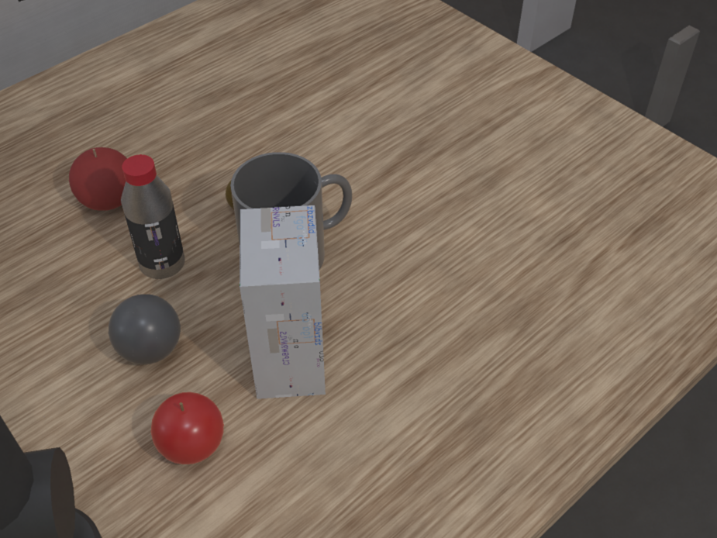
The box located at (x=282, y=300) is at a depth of 73.1 cm.
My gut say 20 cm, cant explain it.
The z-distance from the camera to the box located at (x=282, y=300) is 73.1 cm.
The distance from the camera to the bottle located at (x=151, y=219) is 86.9 cm.
